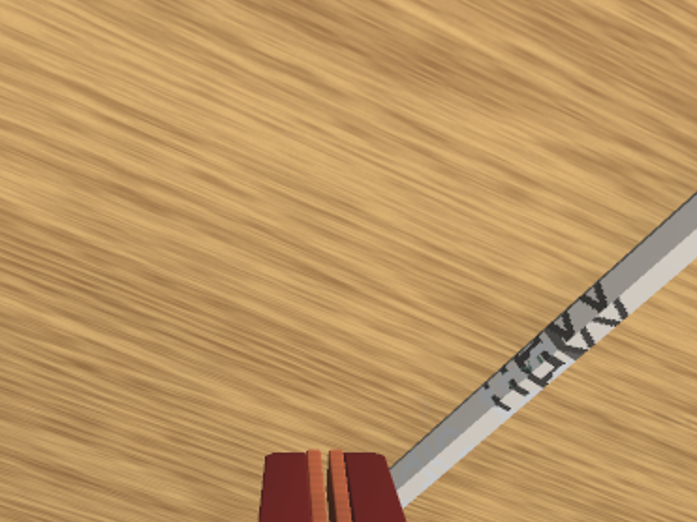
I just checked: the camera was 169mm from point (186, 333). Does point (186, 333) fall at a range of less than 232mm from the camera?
yes
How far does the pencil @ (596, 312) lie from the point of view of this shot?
161mm.
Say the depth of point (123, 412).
179mm.
